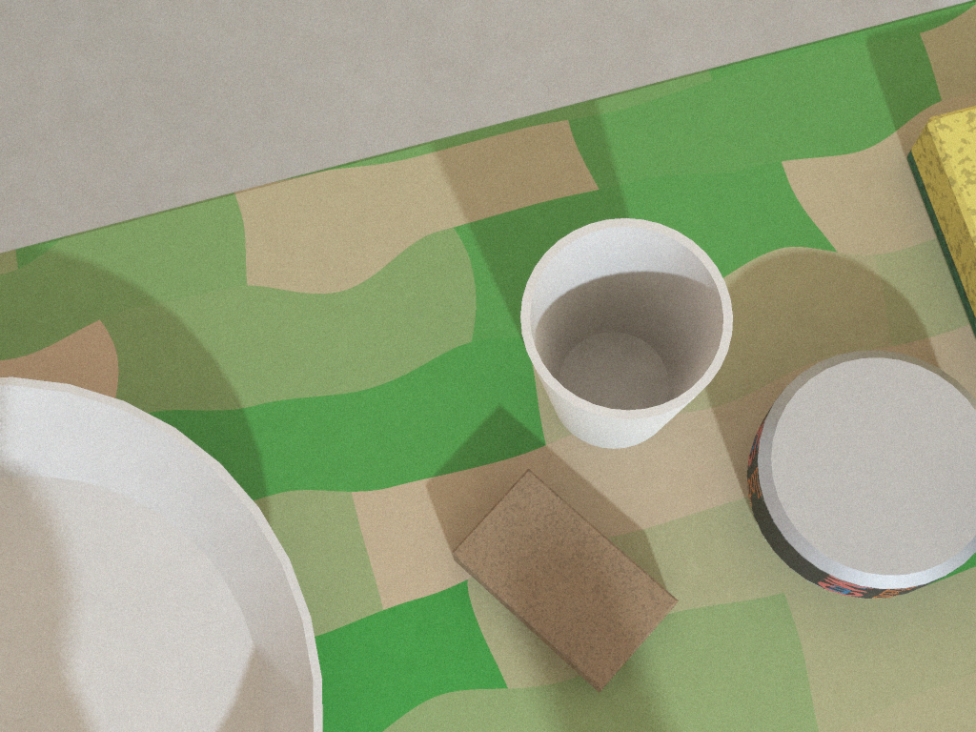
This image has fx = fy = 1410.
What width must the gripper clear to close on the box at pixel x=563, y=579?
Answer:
4.2cm
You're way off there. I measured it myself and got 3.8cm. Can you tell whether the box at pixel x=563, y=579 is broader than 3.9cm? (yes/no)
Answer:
No
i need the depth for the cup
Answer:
48.6cm
